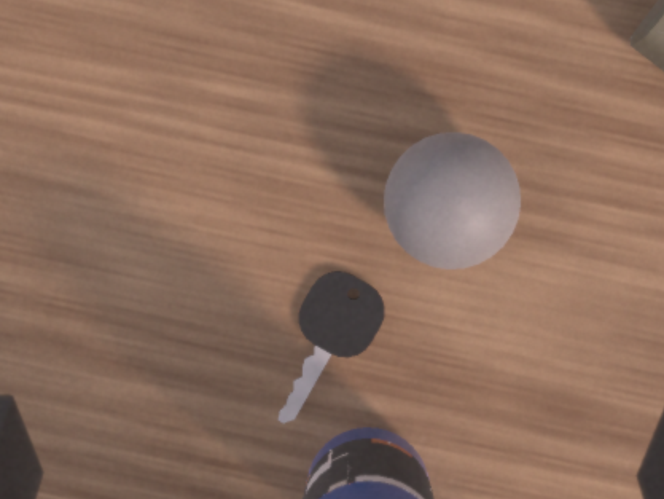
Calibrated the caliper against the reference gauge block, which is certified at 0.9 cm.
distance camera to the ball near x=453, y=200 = 24.6 cm.
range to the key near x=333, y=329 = 28.7 cm.
